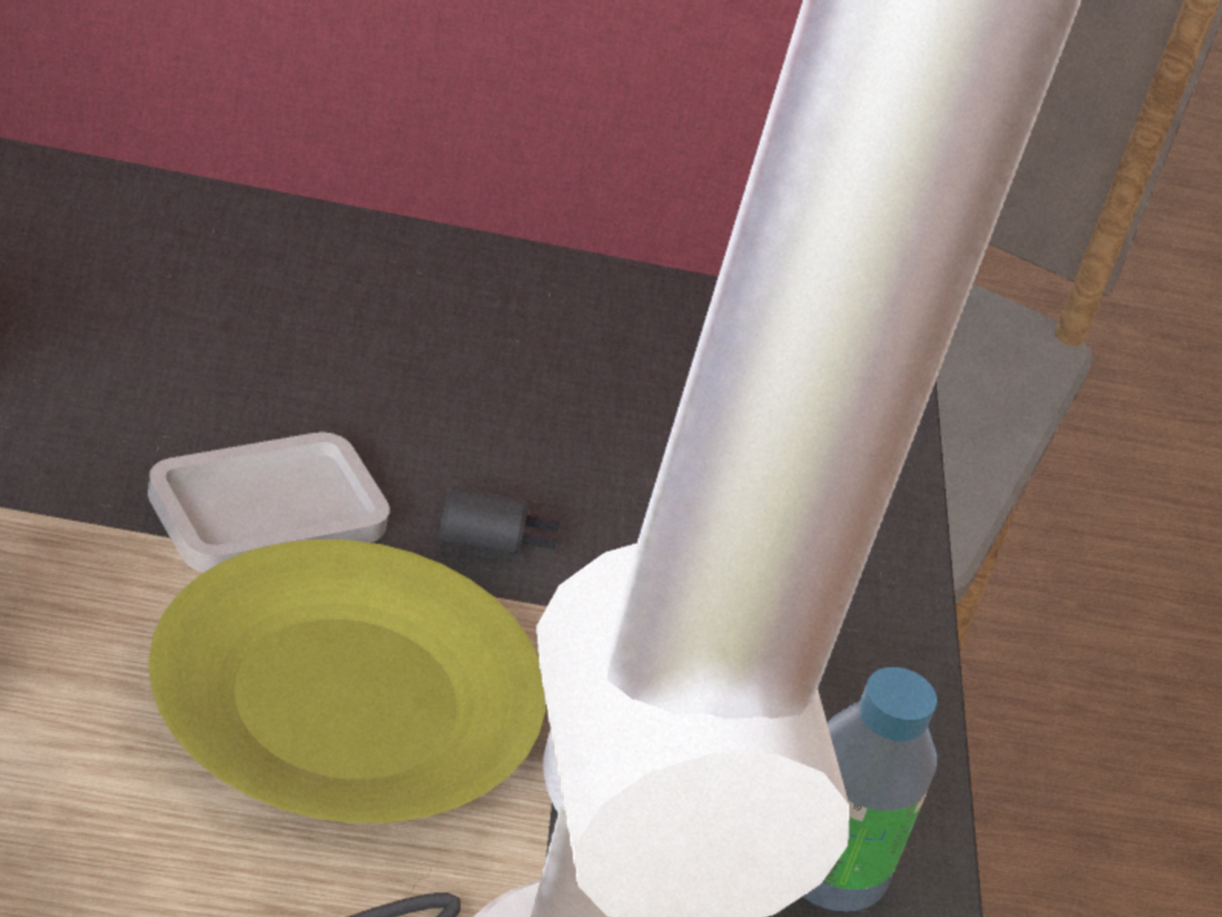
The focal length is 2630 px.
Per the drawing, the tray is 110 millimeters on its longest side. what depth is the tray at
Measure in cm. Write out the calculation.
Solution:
Real span ≈ 11.0 cm (your figure)
Edge pixels: (160, 519), (372, 482)
Span in pixels = √((372 - 160)² + (519 - 482)²) = 215 px
Distance from the camera = focal length × real span / span in pixels = 2630 × 11.0 / 215 = 134.6 cm
